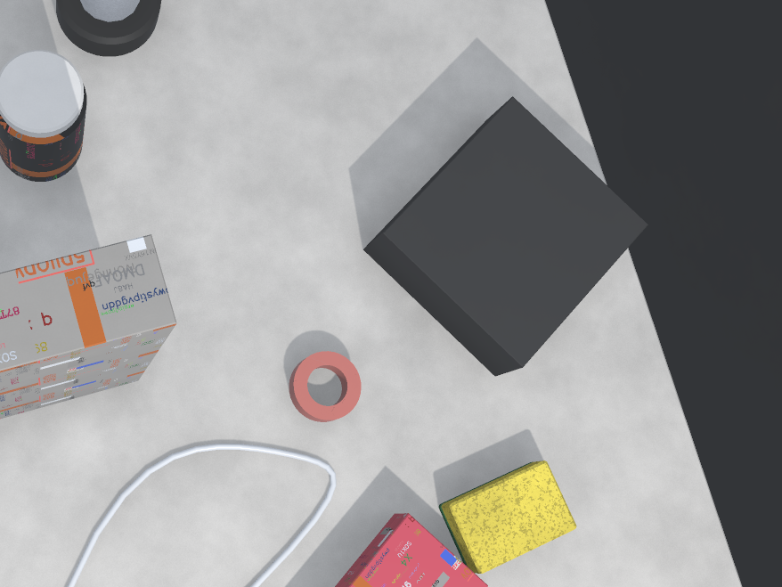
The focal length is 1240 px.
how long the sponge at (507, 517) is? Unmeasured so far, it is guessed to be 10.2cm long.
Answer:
Roughly 9.2cm.
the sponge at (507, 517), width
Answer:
My estimate is 5.9cm.
